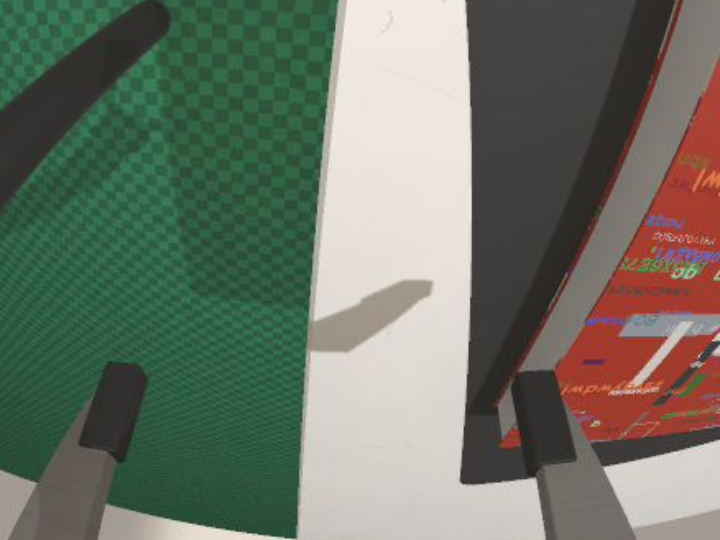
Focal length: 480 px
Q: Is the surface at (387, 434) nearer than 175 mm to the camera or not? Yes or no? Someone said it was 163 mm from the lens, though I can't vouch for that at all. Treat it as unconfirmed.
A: no
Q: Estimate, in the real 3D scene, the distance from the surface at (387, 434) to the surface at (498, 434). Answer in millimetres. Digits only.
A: 61
